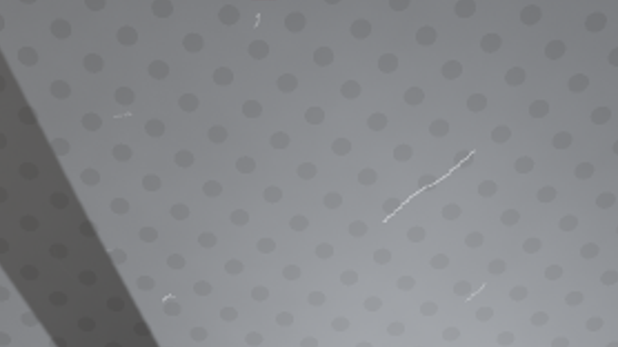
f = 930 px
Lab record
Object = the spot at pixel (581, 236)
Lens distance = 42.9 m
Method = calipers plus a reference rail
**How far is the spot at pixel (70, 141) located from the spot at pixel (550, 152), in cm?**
20.7 centimeters.

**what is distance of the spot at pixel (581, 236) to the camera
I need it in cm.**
I think there's been a mix-up: it looks like 42.9 centimeters, not 42.9 m.

